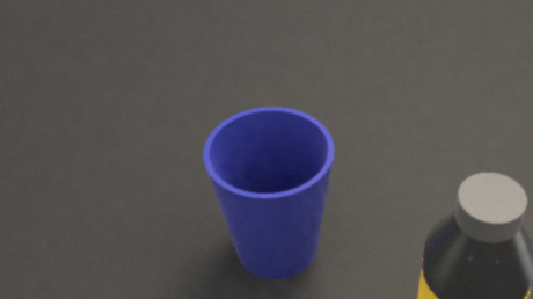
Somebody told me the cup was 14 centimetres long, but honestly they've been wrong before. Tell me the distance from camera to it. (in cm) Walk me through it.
Physical size ≈ 9.8 cm
Opposite edges: (252, 109), (309, 264)
Size in pixels = √((309 - 252)² + (264 - 109)²) = 165 px
Focal length ≈ 780 px
Distance from the camera = focal length × physical size / size in pixels = 780 × 9.8 / 165 = 46.3 cm
